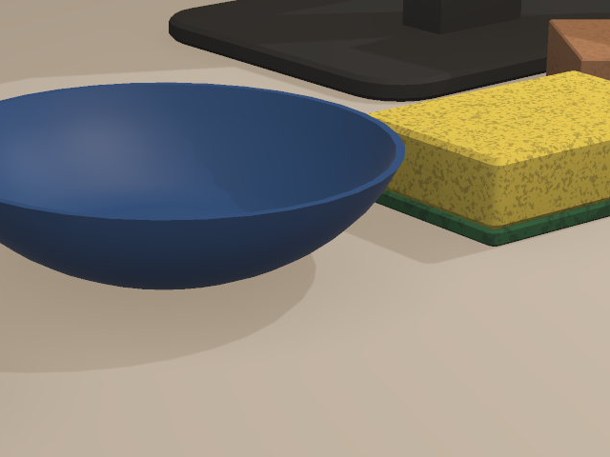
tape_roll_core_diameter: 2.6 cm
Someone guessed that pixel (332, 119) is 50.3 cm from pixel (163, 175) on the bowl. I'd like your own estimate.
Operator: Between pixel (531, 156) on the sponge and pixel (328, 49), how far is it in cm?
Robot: around 24.1 cm
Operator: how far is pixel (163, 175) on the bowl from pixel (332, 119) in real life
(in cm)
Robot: around 6.6 cm
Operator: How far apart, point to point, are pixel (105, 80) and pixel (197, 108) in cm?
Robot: around 16.5 cm
